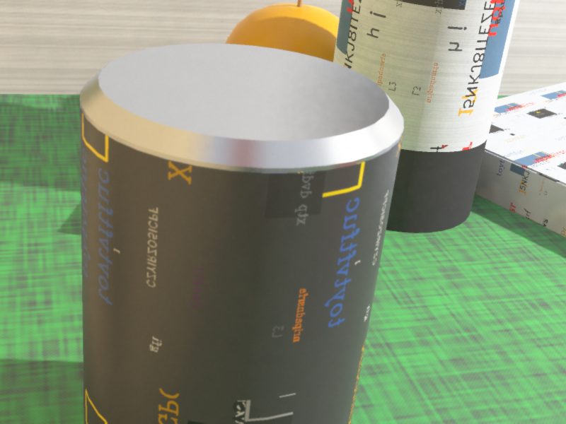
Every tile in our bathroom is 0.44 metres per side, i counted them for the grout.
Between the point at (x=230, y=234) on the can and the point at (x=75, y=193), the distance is 0.22 metres.
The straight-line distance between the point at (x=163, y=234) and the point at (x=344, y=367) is 0.06 metres.
